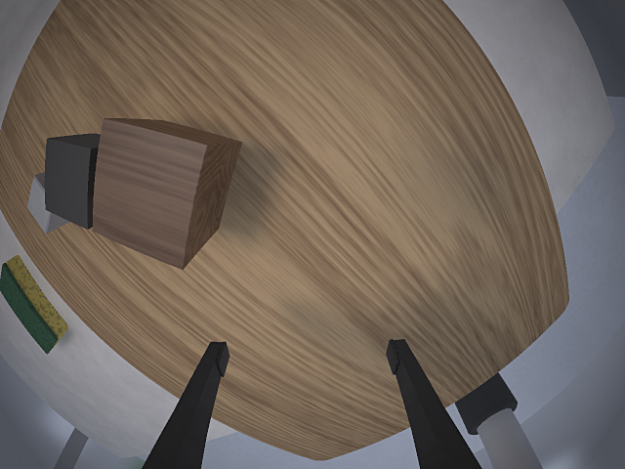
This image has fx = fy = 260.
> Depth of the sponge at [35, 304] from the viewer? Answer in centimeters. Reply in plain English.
The depth of the sponge at [35, 304] is 16.2 cm.
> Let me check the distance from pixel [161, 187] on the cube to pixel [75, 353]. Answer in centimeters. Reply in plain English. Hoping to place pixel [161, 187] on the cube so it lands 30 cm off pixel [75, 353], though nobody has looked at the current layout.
The straight-line distance between pixel [161, 187] on the cube and pixel [75, 353] is 32.6 cm.
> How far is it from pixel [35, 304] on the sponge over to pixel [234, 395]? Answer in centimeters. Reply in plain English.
The straight-line distance between pixel [35, 304] on the sponge and pixel [234, 395] is 25.1 cm.
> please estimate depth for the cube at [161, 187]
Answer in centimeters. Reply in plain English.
In camera coordinates, the cube at [161, 187] has a depth of 9.1 cm.
